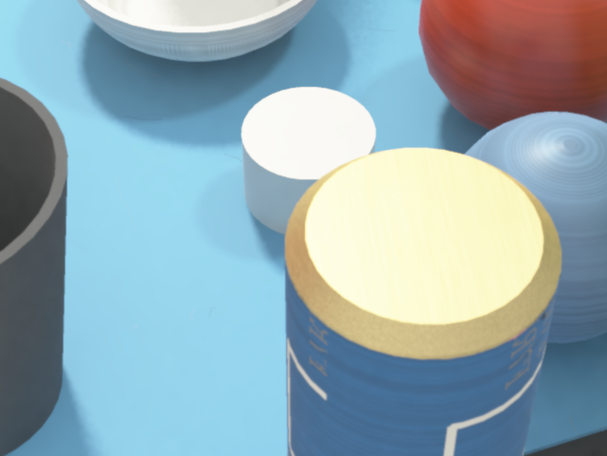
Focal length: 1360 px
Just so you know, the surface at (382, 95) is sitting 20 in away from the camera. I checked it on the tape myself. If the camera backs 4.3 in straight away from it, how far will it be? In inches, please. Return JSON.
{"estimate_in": 24.3}

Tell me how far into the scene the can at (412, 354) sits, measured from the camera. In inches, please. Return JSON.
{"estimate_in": 10.1}

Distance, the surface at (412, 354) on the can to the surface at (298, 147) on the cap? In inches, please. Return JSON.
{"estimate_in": 7.9}

